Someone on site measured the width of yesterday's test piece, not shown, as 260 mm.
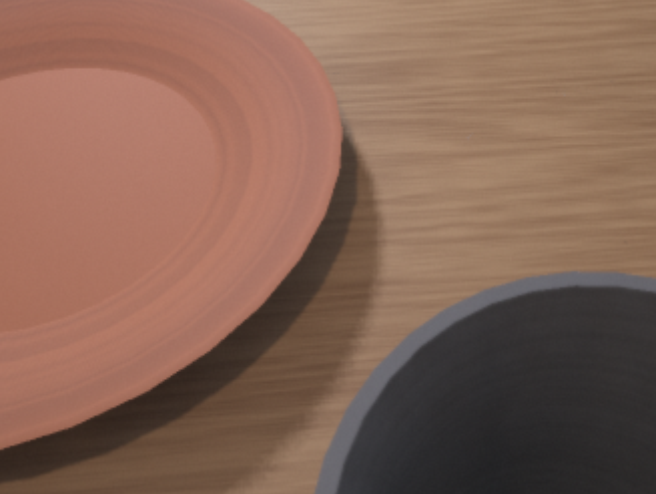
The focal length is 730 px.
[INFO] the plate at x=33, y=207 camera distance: 294 mm
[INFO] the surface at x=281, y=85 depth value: 311 mm
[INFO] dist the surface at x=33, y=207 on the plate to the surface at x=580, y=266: 208 mm
